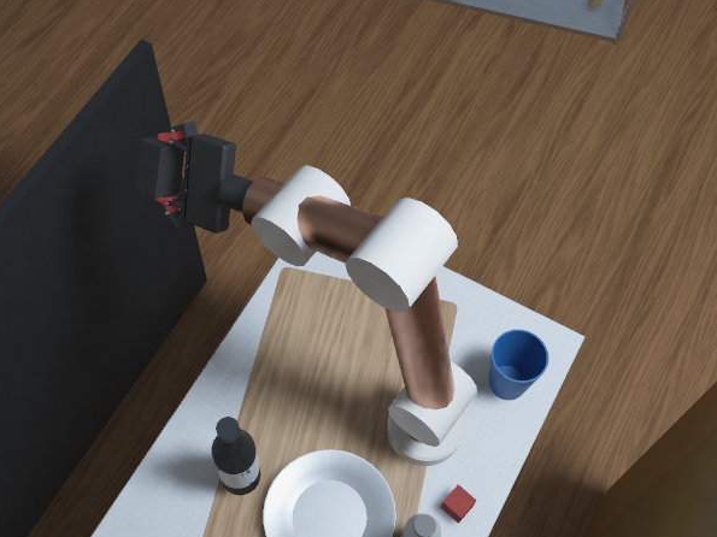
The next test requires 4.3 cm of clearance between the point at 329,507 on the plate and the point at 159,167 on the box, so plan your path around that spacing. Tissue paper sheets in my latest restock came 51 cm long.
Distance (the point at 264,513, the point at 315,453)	11.6 cm
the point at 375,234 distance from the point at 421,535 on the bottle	46.5 cm
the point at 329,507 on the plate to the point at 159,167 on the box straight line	55.5 cm
